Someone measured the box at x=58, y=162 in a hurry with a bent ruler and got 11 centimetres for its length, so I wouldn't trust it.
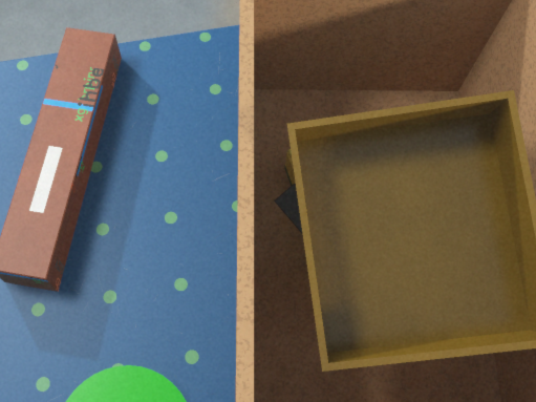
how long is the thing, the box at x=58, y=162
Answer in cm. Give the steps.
Distance from the camera ≈ 56.1 cm
Edge pixels: (22, 284), (91, 31)
Size in pixels = √((91 − 22)² + (284 − 31)²) = 262 px
Focal length ≈ 700 px
True size = distance from the camera × size in pixels ÷ focal length = 56.1 × 262 ÷ 700 = 21.0 cm
